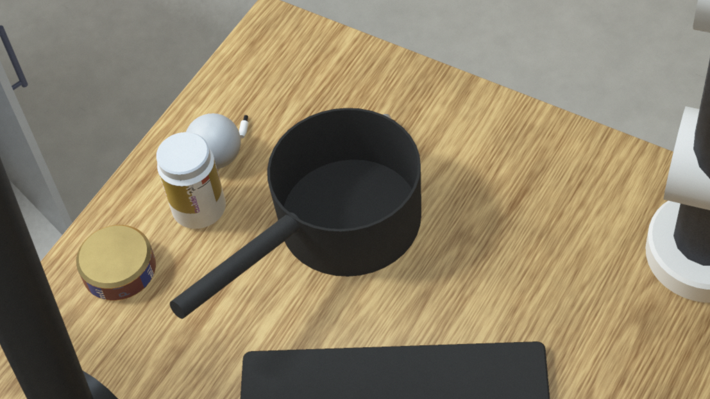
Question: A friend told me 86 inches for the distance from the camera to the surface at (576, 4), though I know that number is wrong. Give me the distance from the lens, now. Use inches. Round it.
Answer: 111

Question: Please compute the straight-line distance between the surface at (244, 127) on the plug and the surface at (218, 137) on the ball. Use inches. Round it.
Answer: 3

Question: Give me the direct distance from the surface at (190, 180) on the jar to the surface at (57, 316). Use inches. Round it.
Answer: 18

